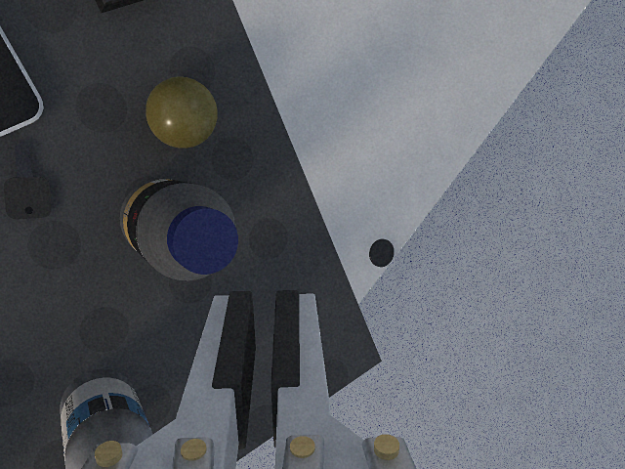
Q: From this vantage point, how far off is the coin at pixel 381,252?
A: 0.417 metres
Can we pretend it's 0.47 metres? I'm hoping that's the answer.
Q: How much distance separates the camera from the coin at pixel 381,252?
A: 0.417 metres
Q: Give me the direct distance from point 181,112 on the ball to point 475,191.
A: 1.028 metres
